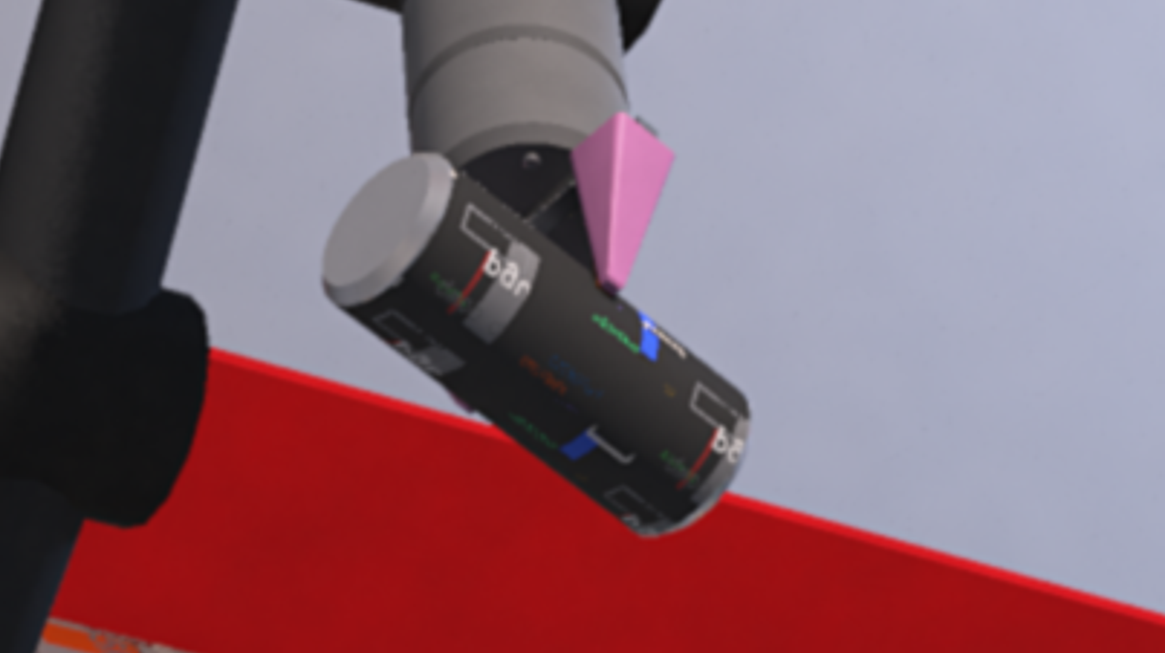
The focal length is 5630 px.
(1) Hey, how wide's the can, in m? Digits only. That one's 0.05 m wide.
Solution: 0.05
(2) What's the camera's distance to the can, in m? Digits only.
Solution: 1.58
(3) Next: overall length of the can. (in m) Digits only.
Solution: 0.14
